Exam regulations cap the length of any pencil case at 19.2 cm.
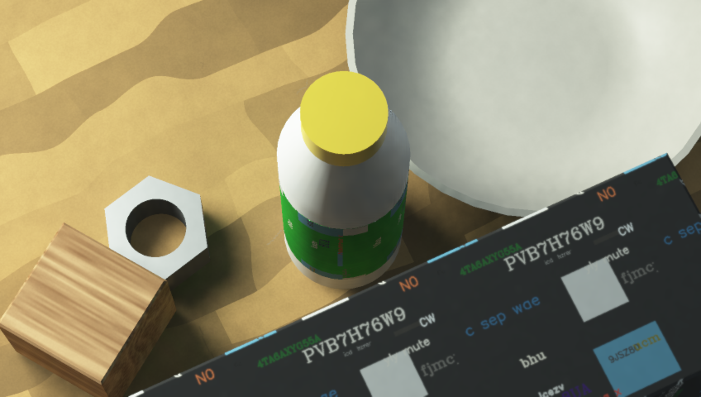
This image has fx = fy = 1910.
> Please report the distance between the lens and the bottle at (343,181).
66.5 cm
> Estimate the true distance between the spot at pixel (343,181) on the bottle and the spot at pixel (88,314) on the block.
12.3 cm
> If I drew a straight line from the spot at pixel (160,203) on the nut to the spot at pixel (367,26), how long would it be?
11.1 cm
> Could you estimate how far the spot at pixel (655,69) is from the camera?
79.4 cm
